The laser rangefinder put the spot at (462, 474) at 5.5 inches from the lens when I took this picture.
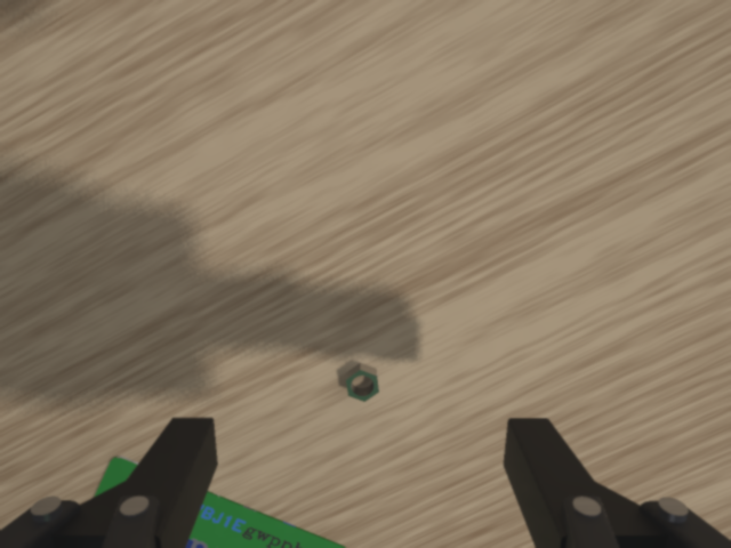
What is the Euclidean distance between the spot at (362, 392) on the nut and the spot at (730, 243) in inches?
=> Straight line: 3.6 inches.
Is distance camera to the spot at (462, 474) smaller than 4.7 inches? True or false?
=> False
